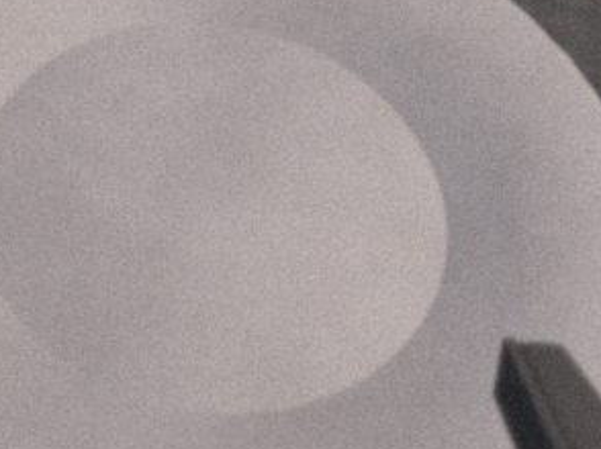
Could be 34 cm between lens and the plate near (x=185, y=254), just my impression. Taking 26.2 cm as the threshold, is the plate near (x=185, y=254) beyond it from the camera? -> No.
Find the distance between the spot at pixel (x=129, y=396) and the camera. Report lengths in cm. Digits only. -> 14.8
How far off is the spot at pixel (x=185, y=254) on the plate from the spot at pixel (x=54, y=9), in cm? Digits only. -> 7.4
